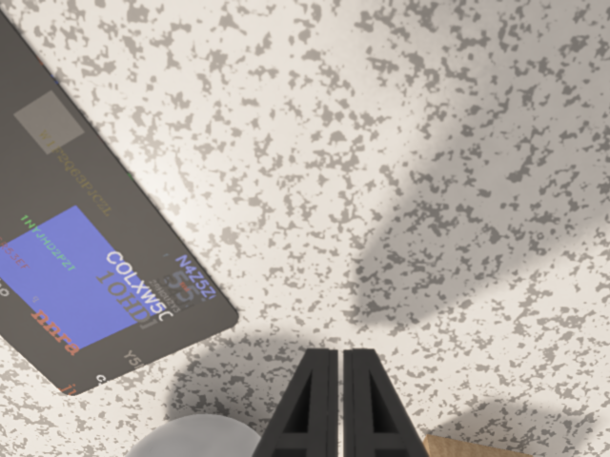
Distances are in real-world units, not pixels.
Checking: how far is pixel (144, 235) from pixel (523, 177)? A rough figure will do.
about 8 centimeters
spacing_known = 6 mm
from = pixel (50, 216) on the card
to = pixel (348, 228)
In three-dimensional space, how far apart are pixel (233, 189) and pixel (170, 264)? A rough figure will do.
about 2 centimeters
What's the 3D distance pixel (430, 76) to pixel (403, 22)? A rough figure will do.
about 1 centimeter
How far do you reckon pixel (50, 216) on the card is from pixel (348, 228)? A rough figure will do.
6 mm can't be right. It looks like about 6 centimeters.
